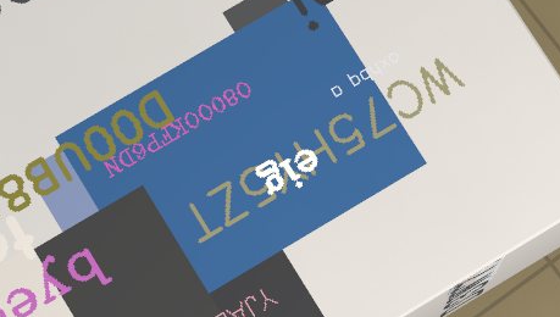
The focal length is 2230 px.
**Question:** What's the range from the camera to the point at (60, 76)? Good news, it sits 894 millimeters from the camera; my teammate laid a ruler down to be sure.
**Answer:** 894 millimeters

